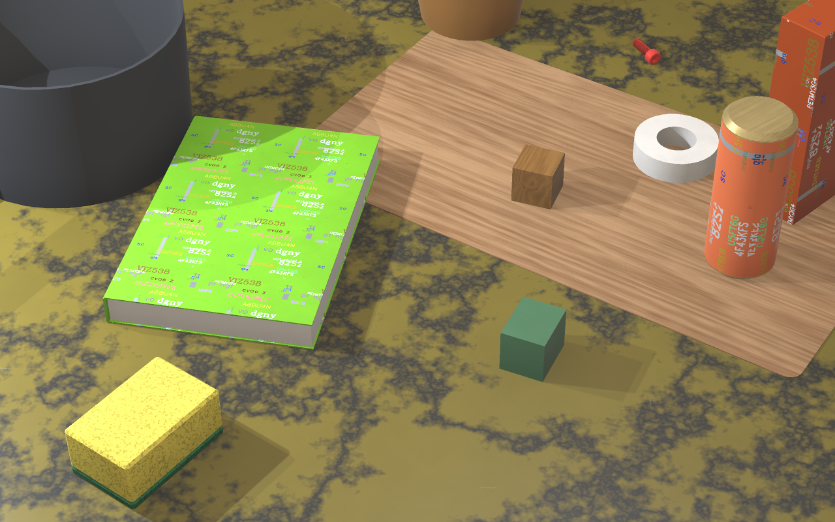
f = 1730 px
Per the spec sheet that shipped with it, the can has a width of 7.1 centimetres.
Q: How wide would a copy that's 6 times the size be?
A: 42.6 centimetres.
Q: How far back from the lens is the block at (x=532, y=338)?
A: About 162.1 centimetres.
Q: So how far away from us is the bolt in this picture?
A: About 204 centimetres.
